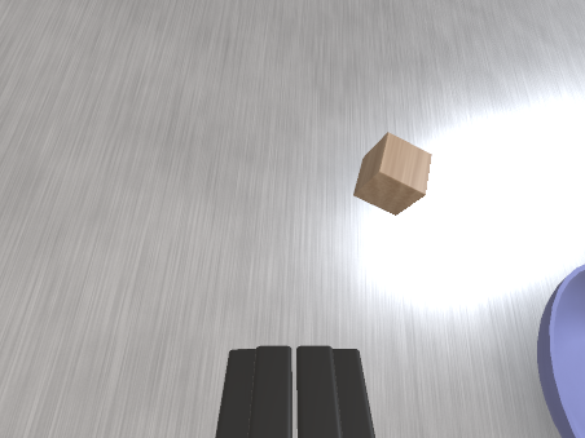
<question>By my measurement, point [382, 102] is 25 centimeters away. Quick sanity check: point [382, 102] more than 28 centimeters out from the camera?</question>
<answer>no</answer>
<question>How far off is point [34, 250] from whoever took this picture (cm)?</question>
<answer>15 centimeters</answer>
